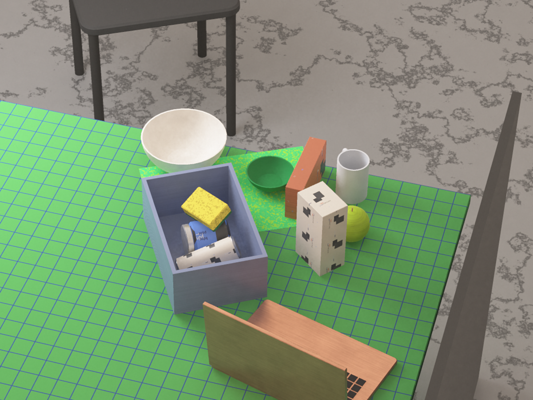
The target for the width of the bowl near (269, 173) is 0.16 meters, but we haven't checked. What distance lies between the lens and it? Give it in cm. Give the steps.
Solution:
Physical size ≈ 9.5 cm
Edges: (249, 163), (287, 181)
Apparent size = √((287 - 249)² + (181 - 163)²) = 42 px
Focal length ≈ 1650 px
Depth = focal length · physical size / apparent size = 1650 · 9.5 / 42 = 373.2 cm
